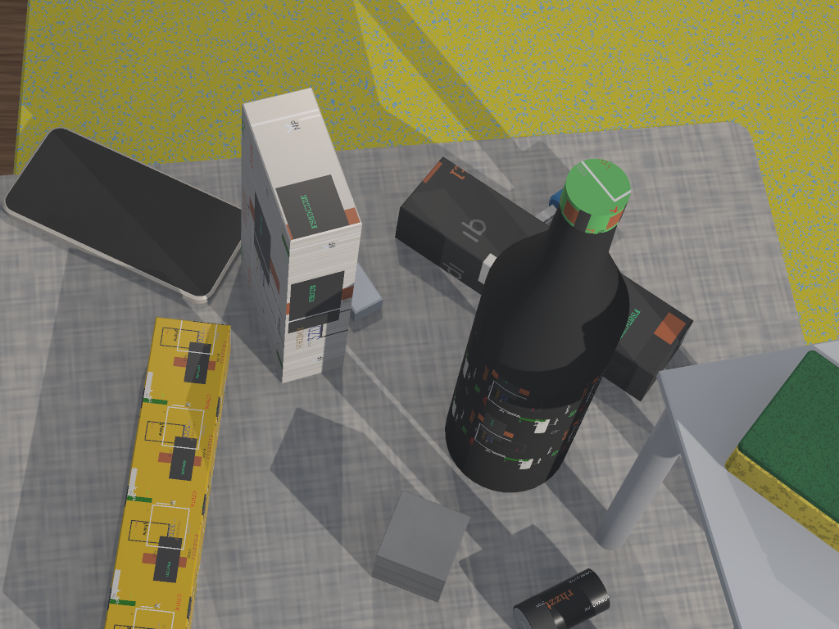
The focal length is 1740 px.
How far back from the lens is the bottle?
87 cm.

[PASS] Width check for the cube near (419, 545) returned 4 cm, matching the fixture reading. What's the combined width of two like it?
8 cm.

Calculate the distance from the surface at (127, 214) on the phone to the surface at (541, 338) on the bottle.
33 cm.

